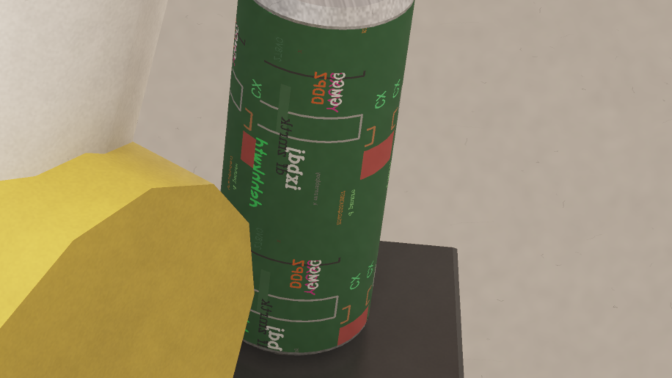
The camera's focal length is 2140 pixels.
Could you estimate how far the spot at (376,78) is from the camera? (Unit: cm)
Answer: 63.9 cm
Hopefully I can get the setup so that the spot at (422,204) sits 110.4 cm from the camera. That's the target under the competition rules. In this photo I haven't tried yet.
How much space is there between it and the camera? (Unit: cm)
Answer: 209.3 cm
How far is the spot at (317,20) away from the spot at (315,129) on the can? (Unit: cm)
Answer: 3.8 cm
